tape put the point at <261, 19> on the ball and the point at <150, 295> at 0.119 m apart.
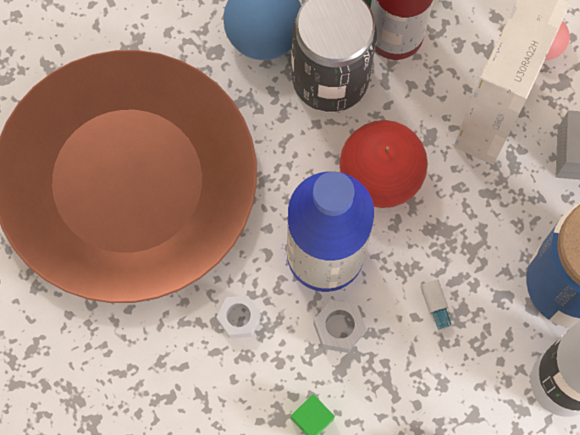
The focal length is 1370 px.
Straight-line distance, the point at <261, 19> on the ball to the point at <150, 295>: 0.119 m.
